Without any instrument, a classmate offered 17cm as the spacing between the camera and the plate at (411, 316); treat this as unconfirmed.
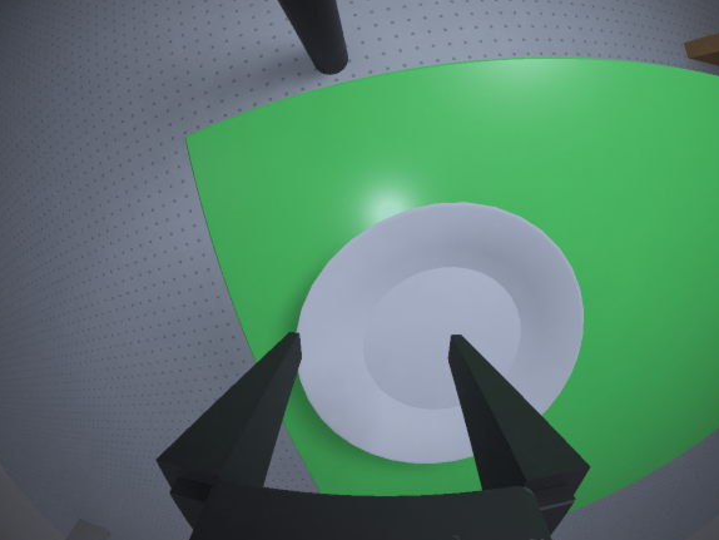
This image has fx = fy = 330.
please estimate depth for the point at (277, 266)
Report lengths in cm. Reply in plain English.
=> The depth at the point at (277, 266) is 23.2cm.
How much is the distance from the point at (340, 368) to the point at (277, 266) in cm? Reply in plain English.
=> A straight line from the point at (340, 368) to the point at (277, 266) would be 8.8cm long.
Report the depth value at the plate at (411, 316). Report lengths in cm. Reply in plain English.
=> Relative to the camera, the plate at (411, 316) sits at a depth of 23.5cm.
